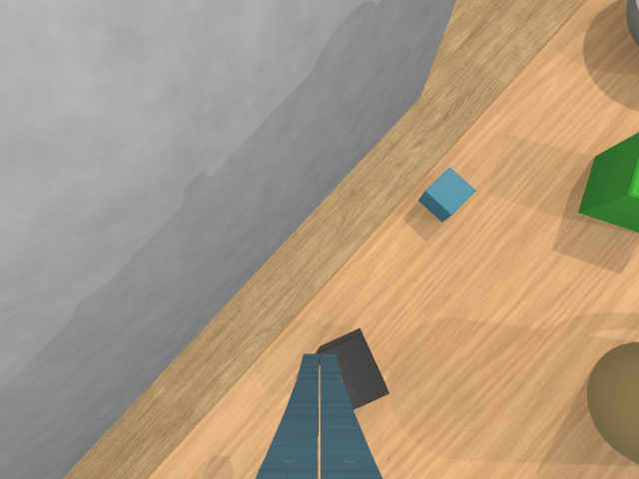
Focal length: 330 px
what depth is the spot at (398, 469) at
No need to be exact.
22 centimeters
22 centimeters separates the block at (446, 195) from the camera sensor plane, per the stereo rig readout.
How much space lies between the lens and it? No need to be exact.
22 centimeters
